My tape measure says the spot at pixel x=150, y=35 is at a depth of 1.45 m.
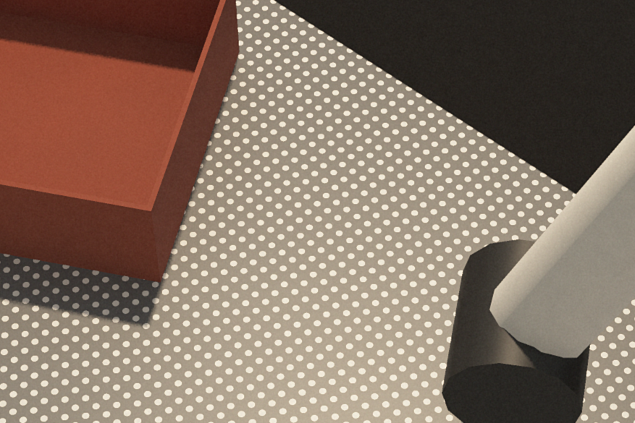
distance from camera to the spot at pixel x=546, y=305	1.006 m.
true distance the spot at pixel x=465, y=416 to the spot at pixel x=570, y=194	0.331 m.
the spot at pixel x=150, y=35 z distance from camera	1.45 m.
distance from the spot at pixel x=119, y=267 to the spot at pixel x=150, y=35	0.203 m.
